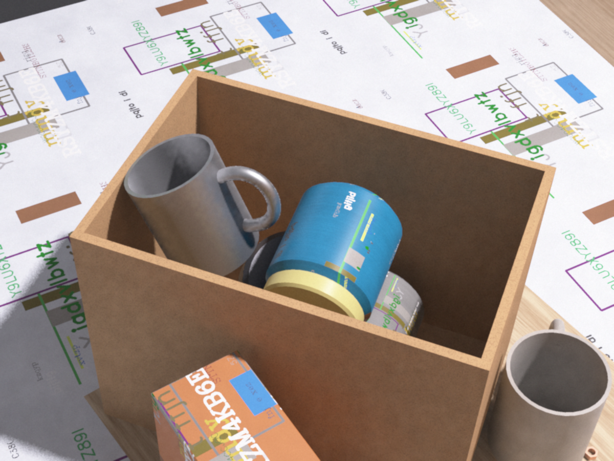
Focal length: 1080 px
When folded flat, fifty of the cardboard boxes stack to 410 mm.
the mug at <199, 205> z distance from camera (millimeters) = 767
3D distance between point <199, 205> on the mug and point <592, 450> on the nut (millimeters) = 393
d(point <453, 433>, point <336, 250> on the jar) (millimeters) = 150
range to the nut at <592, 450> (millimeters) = 898
